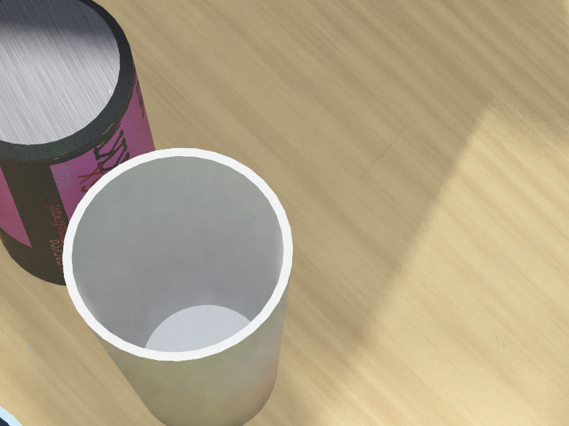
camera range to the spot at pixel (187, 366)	31 inches
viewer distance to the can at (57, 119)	31 inches
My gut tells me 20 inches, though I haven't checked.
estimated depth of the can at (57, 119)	31 inches
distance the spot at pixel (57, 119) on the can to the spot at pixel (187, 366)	4 inches
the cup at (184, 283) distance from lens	35 inches
